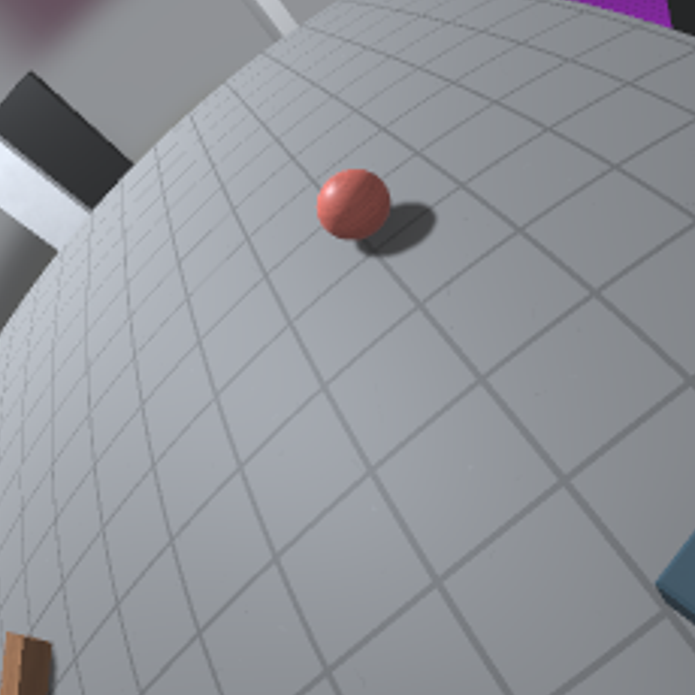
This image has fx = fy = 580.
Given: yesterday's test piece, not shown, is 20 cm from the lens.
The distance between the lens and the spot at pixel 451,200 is 31 cm.
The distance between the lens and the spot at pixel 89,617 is 32 cm.
